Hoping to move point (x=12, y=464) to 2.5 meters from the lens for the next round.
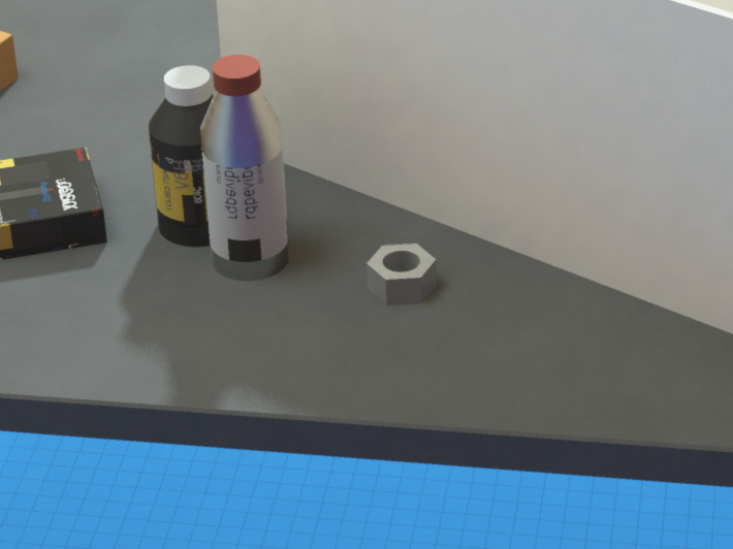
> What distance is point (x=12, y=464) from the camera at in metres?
2.6 meters
